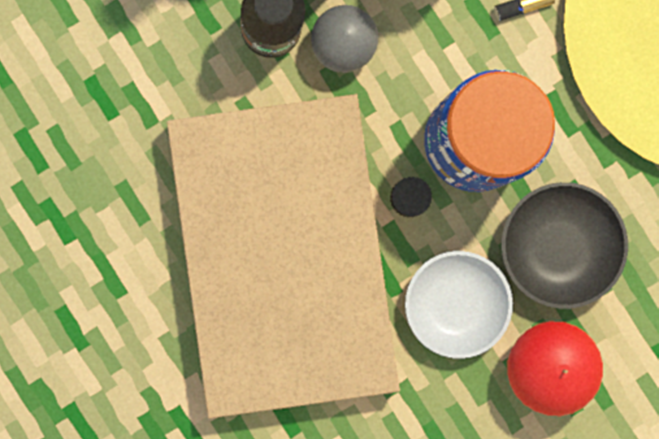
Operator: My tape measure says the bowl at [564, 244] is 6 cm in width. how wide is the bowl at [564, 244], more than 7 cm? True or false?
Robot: false
